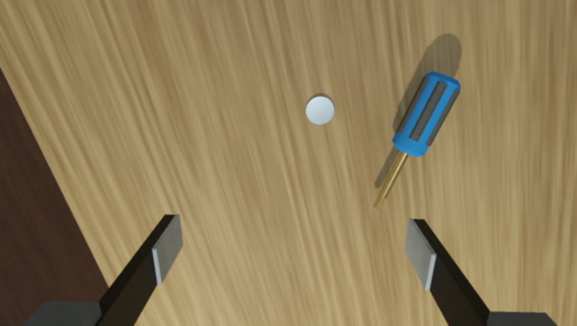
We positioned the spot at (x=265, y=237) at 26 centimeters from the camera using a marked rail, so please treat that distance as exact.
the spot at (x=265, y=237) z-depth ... 26 centimeters
